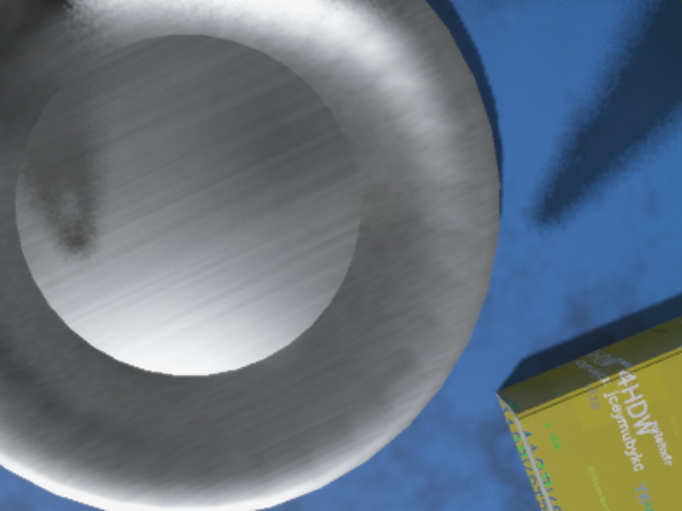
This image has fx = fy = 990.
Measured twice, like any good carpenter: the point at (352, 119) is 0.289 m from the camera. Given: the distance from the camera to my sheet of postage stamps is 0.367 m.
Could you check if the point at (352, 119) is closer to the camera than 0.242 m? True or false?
false

